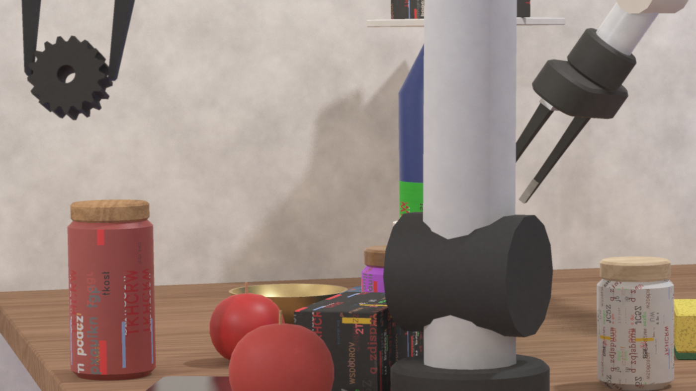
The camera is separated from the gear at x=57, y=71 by 119.3 cm.
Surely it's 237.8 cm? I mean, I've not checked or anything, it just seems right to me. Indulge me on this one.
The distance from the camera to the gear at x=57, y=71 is 119.3 cm.
